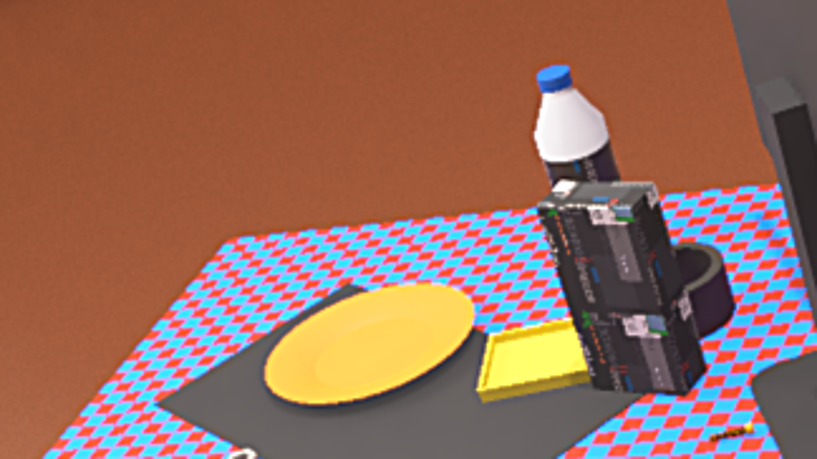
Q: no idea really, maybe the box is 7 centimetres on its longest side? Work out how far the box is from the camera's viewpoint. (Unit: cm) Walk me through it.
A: Physical size ≈ 18.2 cm
Edges: (591, 181), (652, 392)
Apparent size = √((652 - 591)² + (392 - 181)²) = 220 px
Focal length ≈ 2130 px
Depth = focal length × physical size / apparent size = 2130 × 18.2 / 220 = 176.2 cm
